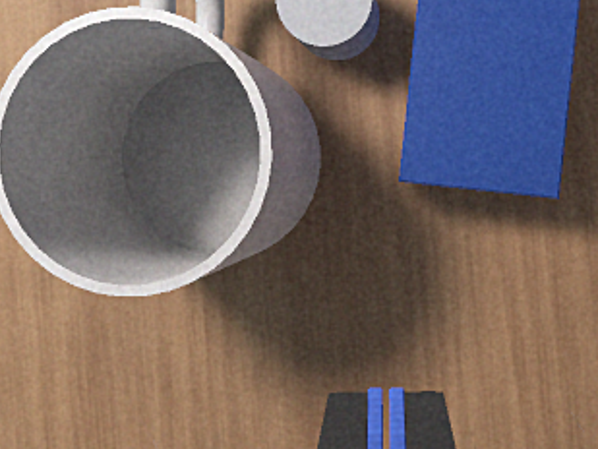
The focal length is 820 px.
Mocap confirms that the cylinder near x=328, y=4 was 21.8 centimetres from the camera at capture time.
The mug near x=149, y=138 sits 25.5 centimetres from the camera.
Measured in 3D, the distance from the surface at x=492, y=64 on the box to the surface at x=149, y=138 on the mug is 10.6 centimetres.
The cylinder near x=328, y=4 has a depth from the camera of 21.8 centimetres.
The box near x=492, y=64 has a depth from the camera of 21.2 centimetres.
